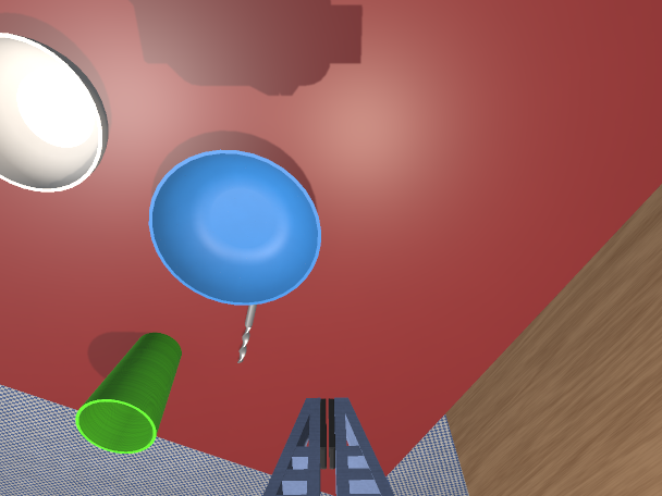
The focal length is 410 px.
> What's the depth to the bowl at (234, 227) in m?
0.397
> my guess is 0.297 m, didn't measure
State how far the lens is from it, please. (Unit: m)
0.397
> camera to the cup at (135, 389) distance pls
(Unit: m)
0.382
